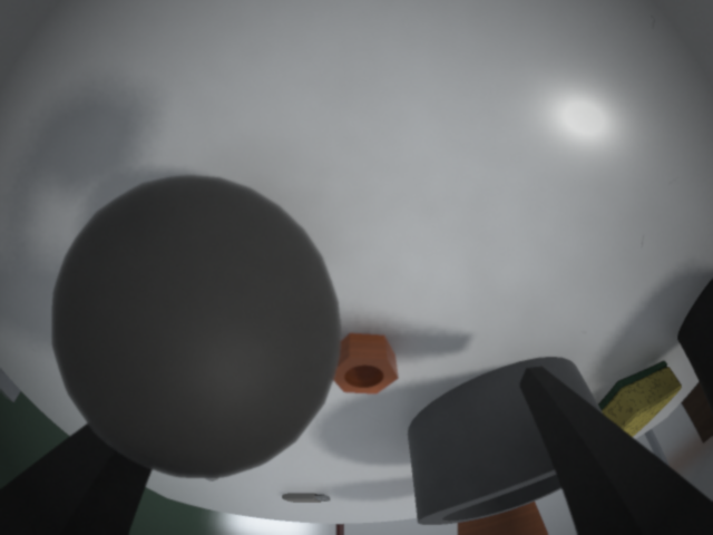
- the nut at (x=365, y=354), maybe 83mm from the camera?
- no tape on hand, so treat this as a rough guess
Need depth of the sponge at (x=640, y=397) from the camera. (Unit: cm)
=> Roughly 11 centimetres from the viewpoint.
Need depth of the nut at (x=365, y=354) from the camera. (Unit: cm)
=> The nut at (x=365, y=354) sits about 8.2 centimetres away.
